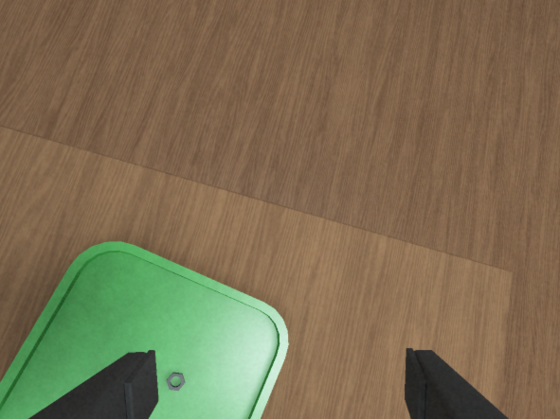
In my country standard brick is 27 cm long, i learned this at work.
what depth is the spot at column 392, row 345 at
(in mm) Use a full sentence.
The z-distance from the camera to the spot at column 392, row 345 is 425 millimetres.
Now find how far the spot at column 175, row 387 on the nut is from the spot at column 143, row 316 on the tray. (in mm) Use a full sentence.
A straight line from the spot at column 143, row 316 on the tray to the spot at column 175, row 387 on the nut would be 64 millimetres long.
